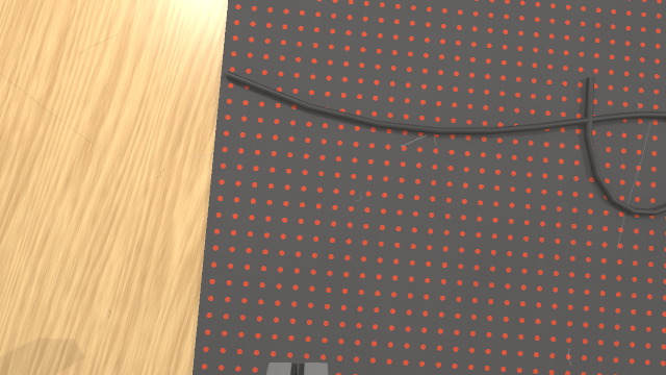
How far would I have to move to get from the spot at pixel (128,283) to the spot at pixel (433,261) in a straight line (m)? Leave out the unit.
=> 0.179
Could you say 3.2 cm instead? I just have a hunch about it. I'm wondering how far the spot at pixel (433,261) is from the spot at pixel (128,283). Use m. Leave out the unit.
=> 0.179
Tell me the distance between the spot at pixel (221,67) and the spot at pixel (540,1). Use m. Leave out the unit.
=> 0.201
